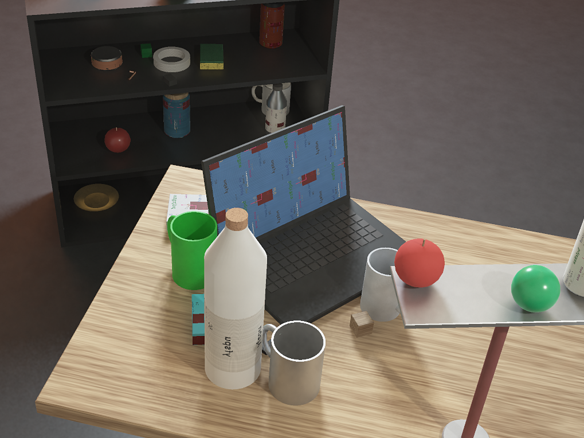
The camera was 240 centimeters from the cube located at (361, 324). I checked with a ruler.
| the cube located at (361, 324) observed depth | 240 centimeters |
